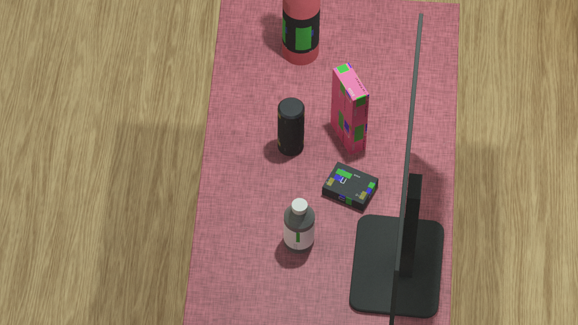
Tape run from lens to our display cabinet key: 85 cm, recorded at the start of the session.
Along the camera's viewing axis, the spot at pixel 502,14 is 544 cm out.
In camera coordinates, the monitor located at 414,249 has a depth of 376 cm.
